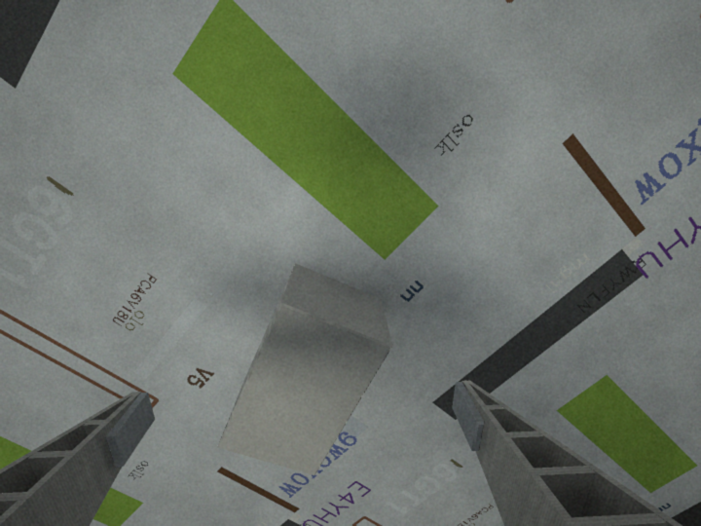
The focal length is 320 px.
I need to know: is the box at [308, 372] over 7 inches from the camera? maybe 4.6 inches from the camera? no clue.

nope

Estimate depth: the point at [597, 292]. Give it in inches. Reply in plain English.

The distance from the camera to the point at [597, 292] is 6.8 inches.

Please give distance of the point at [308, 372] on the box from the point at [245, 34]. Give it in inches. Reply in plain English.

Measured in 3D, the distance from the point at [308, 372] on the box to the point at [245, 34] is 5.5 inches.

